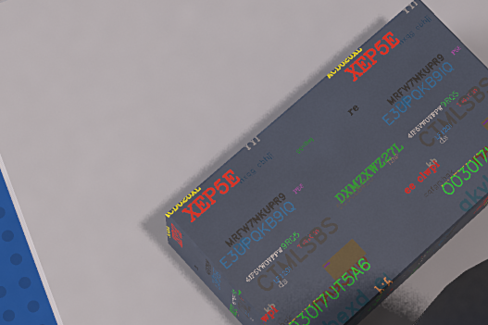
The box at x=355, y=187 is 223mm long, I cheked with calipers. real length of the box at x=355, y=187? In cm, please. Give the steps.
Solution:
Actual size = 22.3 cm (as stated)
There's nothing to calculate: the length is 22.3 cm.
